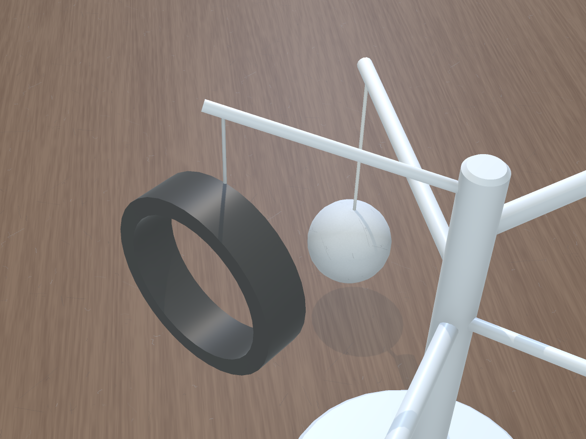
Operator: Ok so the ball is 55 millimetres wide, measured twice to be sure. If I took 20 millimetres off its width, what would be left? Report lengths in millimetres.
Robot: 35 millimetres
